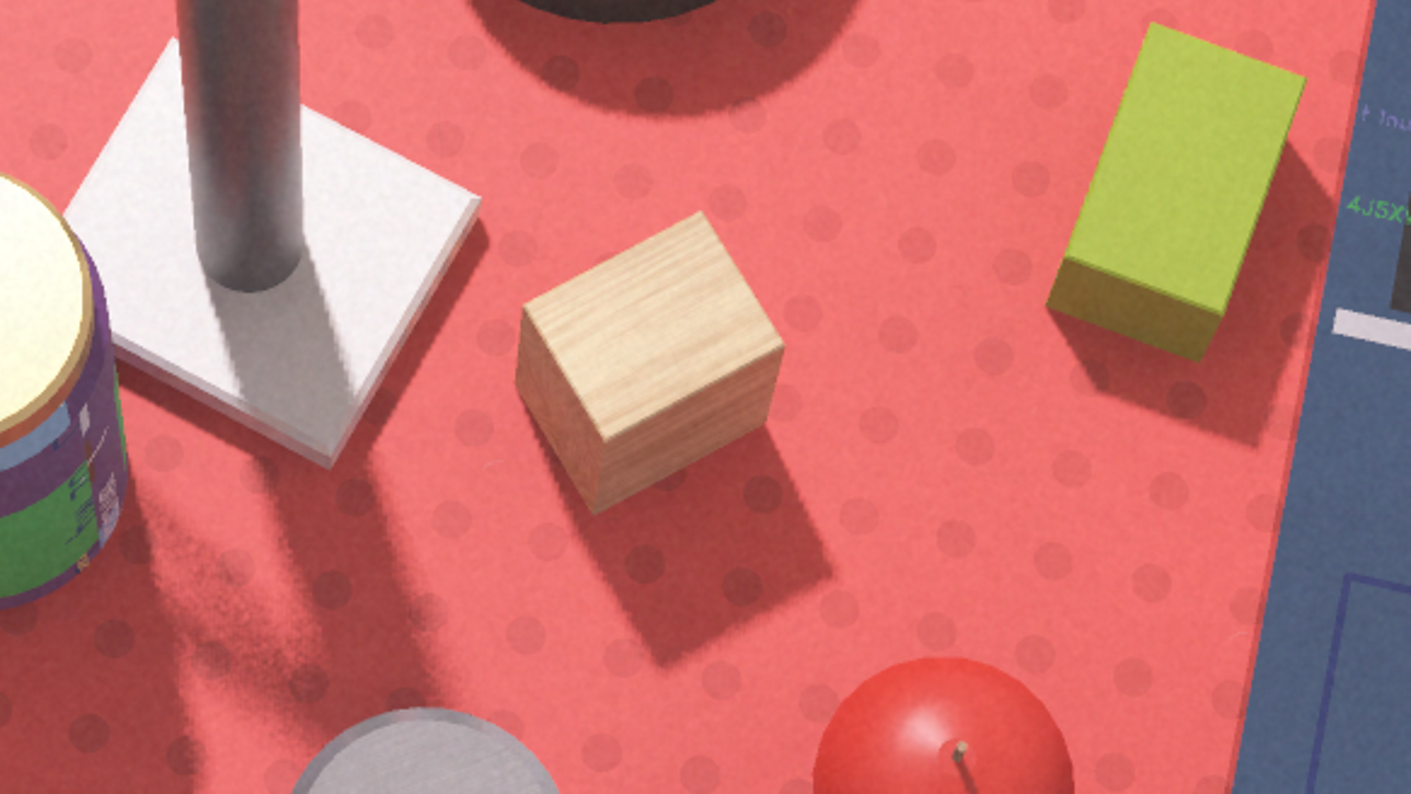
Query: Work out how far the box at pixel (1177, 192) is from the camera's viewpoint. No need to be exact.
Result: Approximately 4 feet.
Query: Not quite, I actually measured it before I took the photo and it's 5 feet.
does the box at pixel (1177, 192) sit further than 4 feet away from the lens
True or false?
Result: True.
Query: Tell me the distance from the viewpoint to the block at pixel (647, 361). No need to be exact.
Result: Approximately 5 feet.
